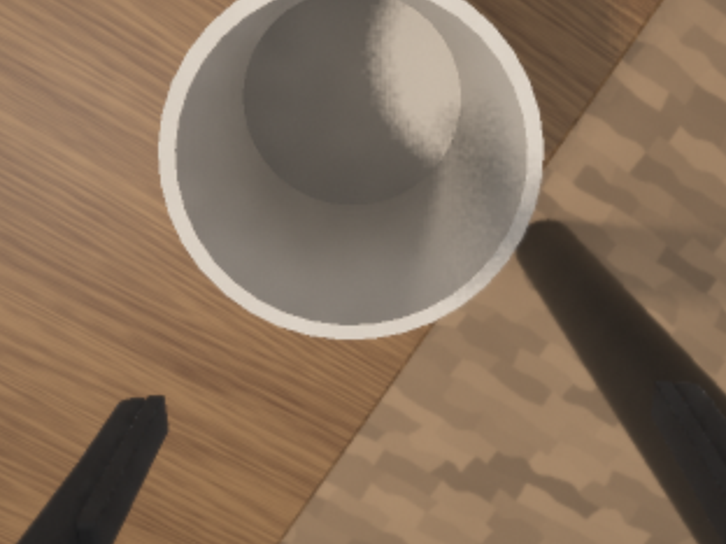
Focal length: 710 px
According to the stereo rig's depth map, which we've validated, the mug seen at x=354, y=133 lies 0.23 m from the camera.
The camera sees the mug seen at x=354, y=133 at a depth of 0.23 m.
